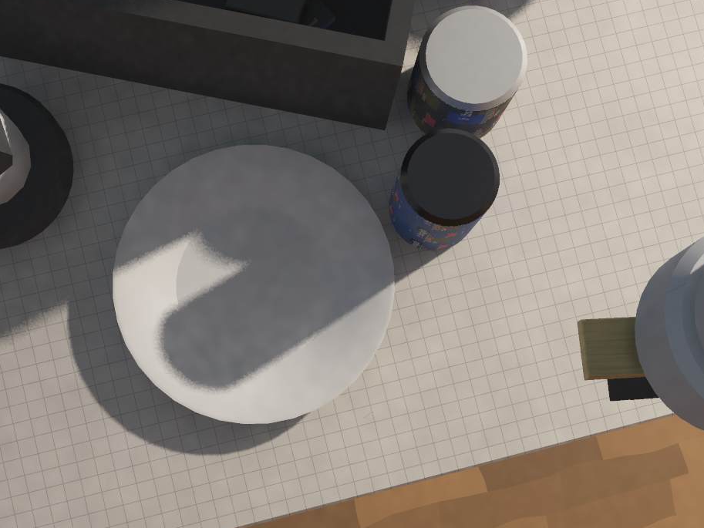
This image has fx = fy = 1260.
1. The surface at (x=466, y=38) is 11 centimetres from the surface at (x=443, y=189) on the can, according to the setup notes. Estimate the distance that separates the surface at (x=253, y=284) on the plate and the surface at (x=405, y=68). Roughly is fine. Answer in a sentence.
It comes to 21 centimetres.
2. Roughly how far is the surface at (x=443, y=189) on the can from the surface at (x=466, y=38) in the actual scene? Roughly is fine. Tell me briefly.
Straight line: 11 centimetres.
